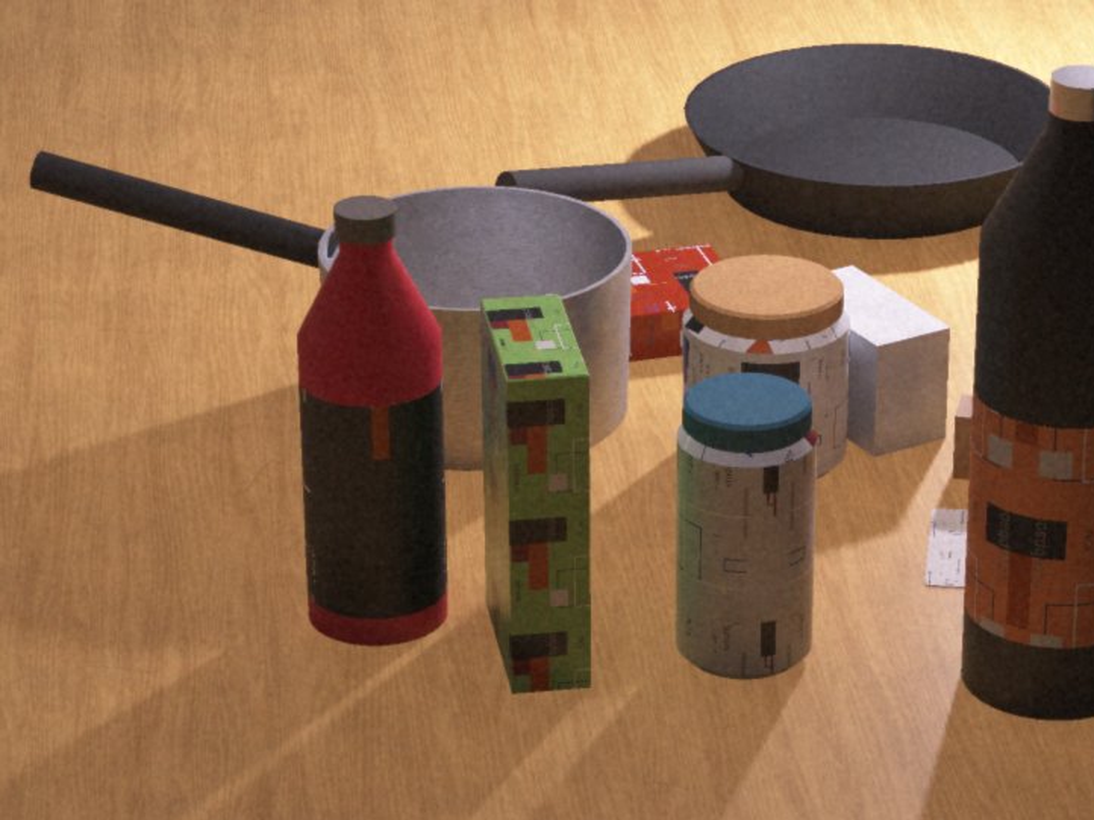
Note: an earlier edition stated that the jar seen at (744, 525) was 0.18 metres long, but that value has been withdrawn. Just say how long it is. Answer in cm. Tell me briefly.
Maybe 15 centimetres.

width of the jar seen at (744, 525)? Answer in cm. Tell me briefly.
The jar seen at (744, 525): about 7 centimetres.

